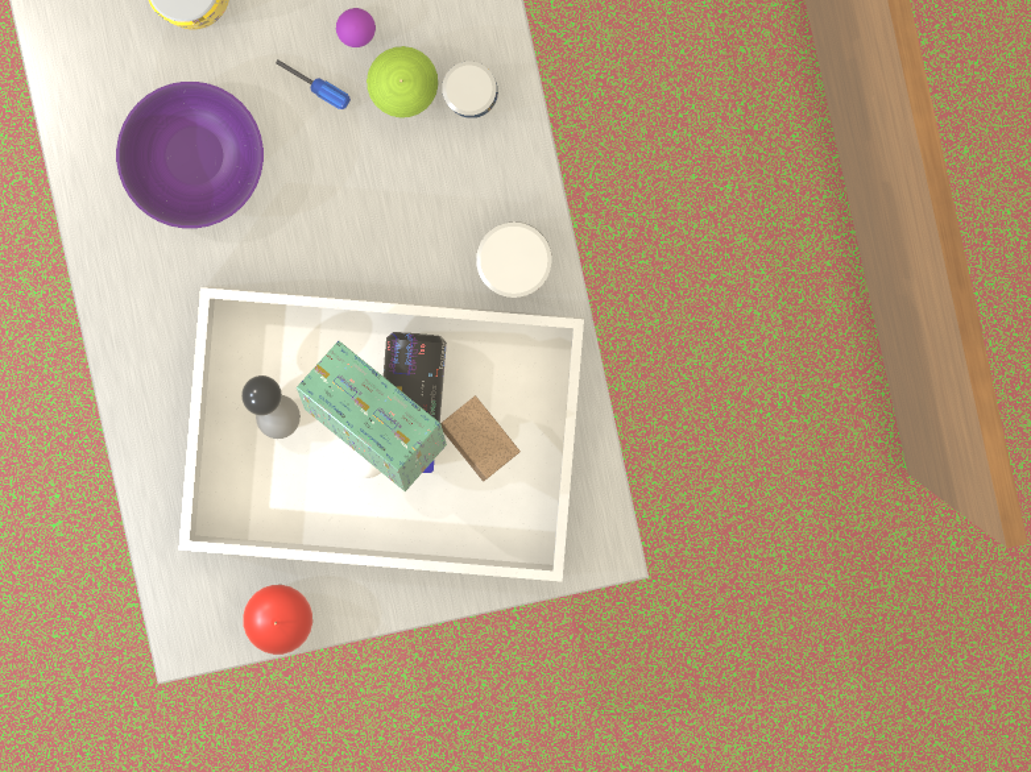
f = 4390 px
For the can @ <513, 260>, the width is 0.07 meters.
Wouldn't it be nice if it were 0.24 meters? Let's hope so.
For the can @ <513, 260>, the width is 0.07 meters.
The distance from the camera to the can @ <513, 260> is 4.3 meters.
